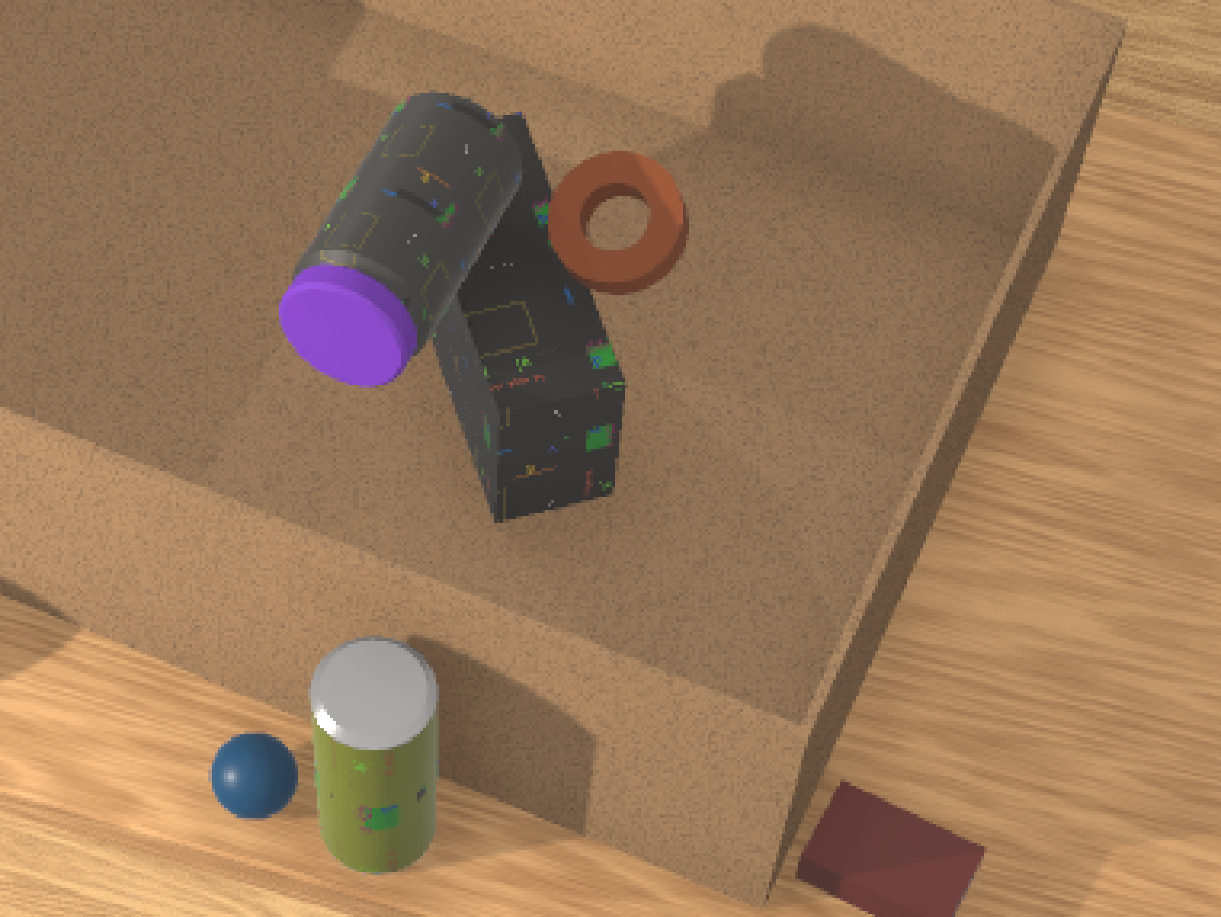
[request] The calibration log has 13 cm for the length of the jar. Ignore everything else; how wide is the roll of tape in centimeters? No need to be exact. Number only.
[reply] 6
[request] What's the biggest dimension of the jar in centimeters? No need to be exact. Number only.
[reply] 13
